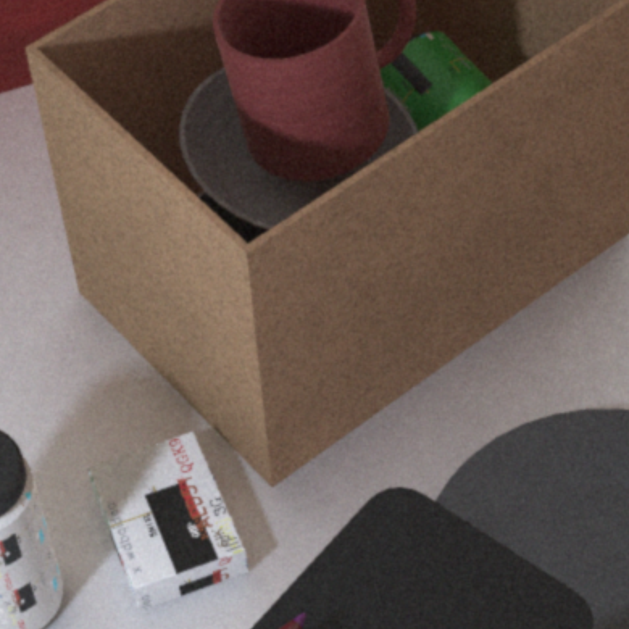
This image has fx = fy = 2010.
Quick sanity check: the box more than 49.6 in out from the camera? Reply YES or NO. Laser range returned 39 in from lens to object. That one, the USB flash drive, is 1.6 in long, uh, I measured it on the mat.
NO

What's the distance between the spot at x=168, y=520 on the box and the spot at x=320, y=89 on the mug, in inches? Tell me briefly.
8.8 in

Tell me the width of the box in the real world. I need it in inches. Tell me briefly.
2.3 in

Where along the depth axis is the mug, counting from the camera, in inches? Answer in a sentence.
That's 37.2 in.

